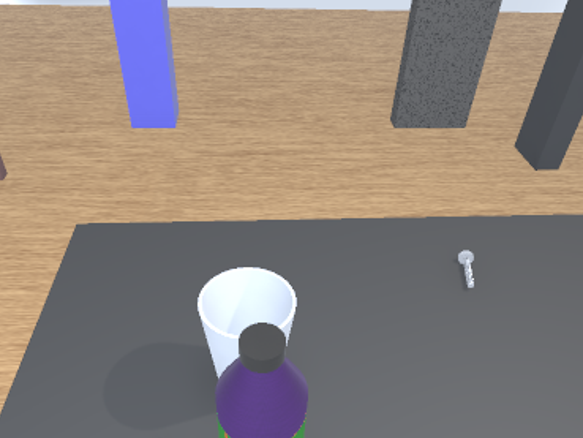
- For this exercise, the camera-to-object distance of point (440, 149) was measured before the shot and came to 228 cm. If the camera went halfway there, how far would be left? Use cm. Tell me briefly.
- That would be 114 cm.
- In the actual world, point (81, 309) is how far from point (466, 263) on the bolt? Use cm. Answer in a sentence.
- A string stretched from point (466, 263) on the bolt to point (81, 309) would measure 42.1 cm.
